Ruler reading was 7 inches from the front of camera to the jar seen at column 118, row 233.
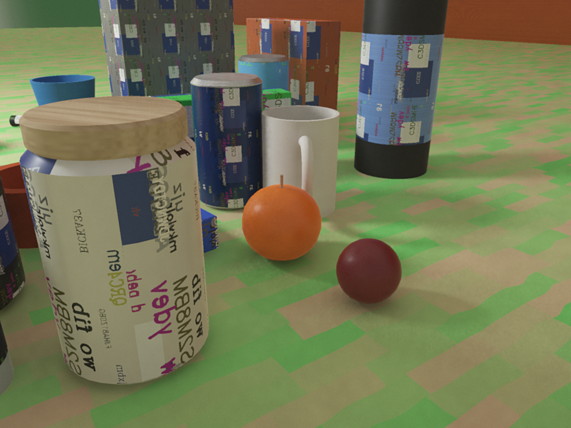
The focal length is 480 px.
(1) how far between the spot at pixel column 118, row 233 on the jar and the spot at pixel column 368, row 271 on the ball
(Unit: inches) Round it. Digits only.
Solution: 5
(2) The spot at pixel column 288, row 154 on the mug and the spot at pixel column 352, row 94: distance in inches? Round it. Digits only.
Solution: 24
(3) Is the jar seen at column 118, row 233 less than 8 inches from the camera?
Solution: Yes
